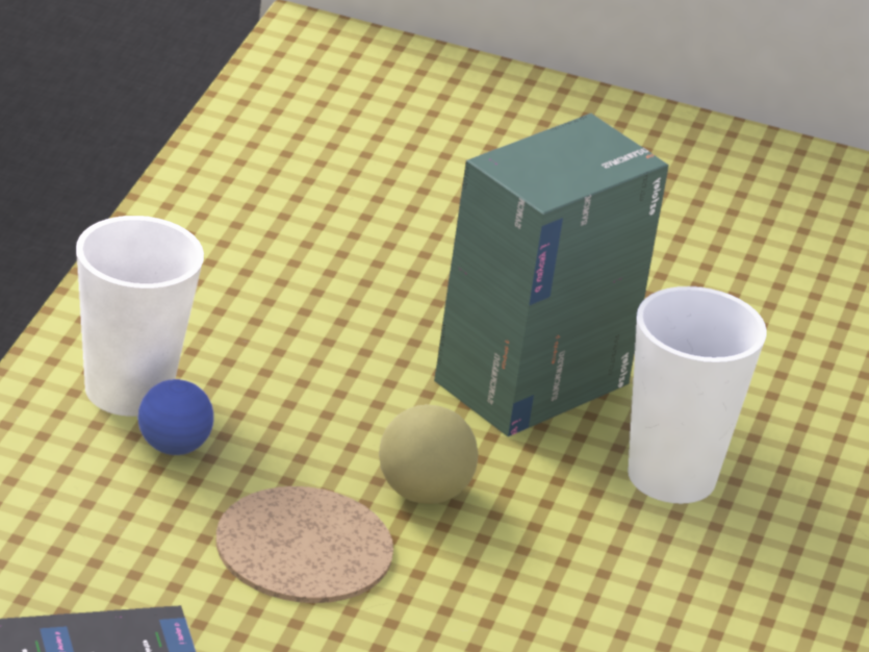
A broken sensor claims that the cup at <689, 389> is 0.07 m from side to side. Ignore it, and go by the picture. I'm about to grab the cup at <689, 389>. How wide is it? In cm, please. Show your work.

Distance from the camera ≈ 199.1 cm
Edge pixels: (633, 391), (744, 398)
Apparent size = √((744 − 633)² + (398 − 391)²) = 111 px
Focal length ≈ 3580 px
Physical size = distance from the camera × apparent size / focal length = 199.1 × 111 / 3580 = 6.2 cm
